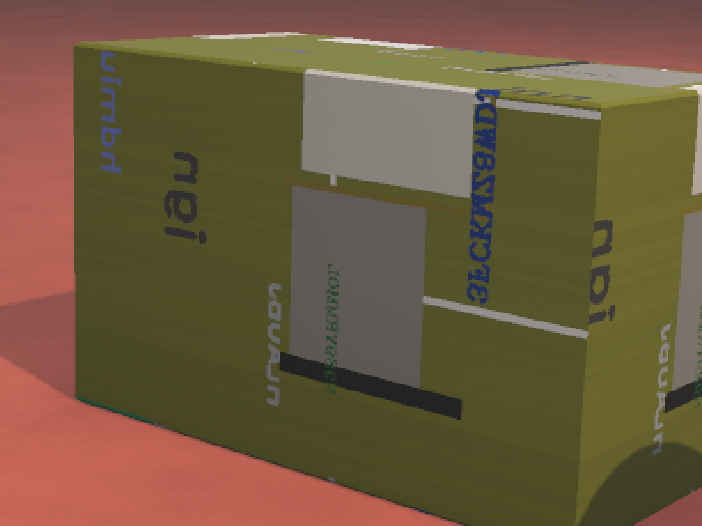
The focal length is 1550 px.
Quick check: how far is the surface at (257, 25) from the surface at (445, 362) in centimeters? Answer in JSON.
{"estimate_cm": 126.2}
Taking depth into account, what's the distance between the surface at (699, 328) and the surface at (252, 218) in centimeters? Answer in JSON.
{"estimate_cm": 8.7}
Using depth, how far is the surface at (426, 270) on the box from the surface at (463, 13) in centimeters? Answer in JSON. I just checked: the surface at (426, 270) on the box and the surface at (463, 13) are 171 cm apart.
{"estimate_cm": 171}
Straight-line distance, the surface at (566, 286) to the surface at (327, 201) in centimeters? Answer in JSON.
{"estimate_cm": 5.6}
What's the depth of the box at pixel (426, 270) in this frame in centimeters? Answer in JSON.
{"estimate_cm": 29.1}
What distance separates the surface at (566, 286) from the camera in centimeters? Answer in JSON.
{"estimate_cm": 27.1}
